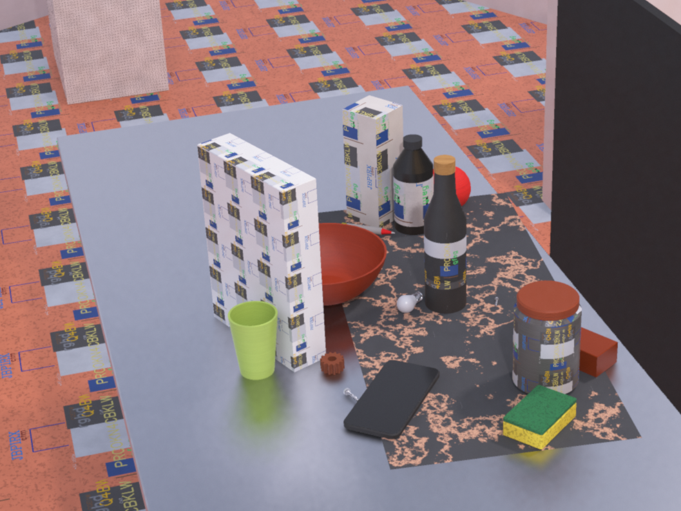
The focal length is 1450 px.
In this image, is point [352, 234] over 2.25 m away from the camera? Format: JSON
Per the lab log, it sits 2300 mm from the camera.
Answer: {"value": true}
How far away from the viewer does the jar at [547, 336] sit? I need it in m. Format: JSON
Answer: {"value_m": 1.93}
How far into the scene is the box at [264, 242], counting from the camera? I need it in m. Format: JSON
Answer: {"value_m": 2.01}
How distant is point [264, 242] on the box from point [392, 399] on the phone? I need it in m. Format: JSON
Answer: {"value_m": 0.28}
